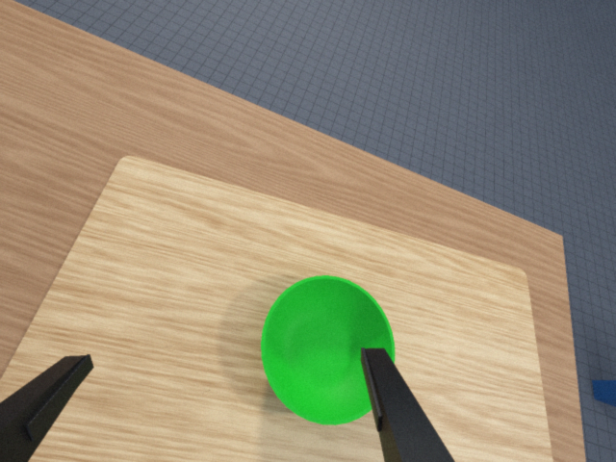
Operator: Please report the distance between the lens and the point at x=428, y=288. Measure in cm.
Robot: Roughly 34.8 cm from the viewpoint.
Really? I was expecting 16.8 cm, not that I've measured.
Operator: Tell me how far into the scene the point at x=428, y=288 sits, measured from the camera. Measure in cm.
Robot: Depth: 34.8 cm.
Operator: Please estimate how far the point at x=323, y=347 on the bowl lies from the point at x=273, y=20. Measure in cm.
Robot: roughly 188.2 cm
